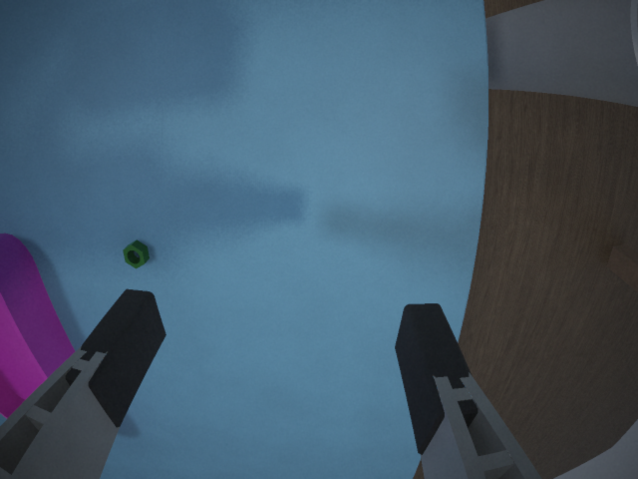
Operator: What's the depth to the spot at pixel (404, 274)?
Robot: ~0.168 metres
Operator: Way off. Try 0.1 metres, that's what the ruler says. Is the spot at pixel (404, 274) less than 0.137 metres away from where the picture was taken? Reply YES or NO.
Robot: YES
